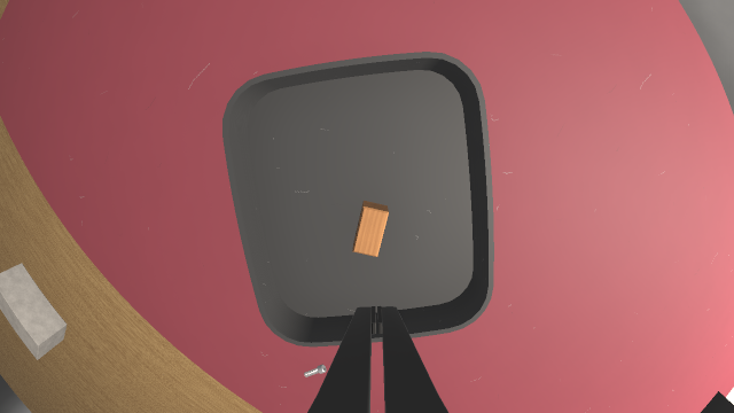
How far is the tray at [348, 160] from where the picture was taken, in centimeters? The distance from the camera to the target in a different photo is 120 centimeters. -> Approx. 26.6 cm
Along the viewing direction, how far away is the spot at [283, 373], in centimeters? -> Approx. 31.8 cm
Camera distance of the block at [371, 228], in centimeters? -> Approx. 25.1 cm
